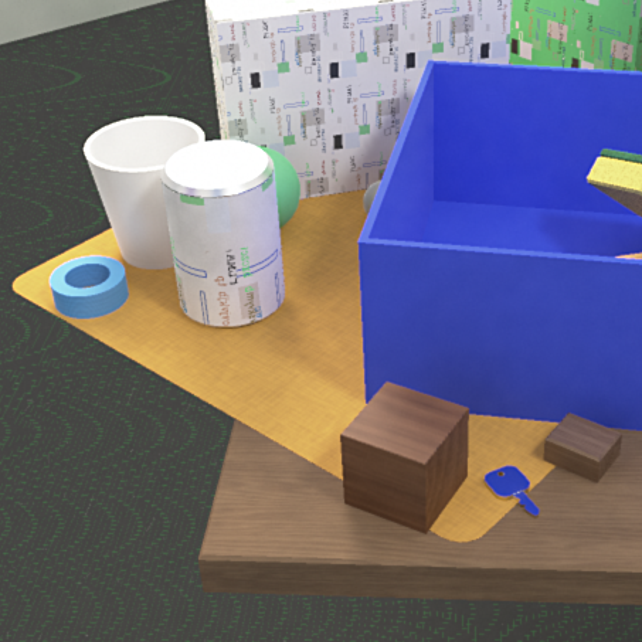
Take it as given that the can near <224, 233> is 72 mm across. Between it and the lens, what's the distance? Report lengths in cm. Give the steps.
True size: about 7.2 cm (given)
Edges: (170, 241), (278, 228)
Size in the image = sqrt((278 - 170)^2 + (241 - 228)^2) = 109 px
Focal length: about 1200 px
Depth = focal length * true size / size in the image = 1200 * 7.2 / 109 = 79.3 cm
